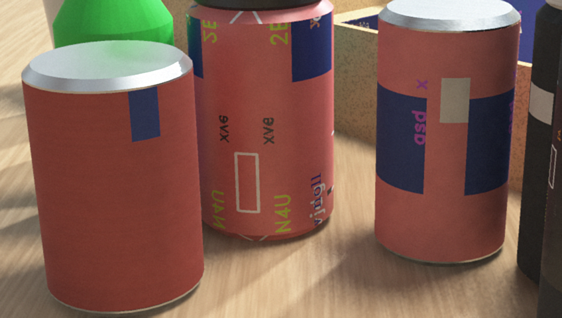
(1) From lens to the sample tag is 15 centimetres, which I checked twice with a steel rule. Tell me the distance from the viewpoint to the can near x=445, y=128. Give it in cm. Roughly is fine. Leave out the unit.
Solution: 42
